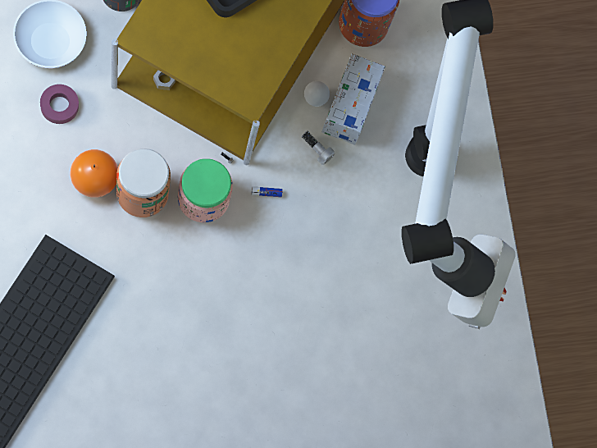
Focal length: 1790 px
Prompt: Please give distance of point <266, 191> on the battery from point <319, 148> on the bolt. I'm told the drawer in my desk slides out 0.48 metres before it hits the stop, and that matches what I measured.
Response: 0.11 metres.

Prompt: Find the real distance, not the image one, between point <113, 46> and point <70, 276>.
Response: 0.38 metres.

